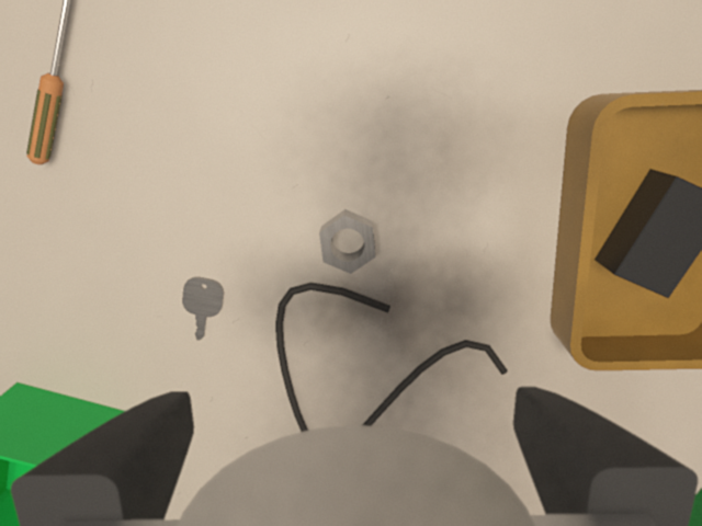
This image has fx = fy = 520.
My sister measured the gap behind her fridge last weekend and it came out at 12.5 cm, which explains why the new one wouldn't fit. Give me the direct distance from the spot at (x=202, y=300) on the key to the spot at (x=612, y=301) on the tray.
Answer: Around 26.5 cm.
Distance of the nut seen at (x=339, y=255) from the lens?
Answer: Around 32.1 cm.
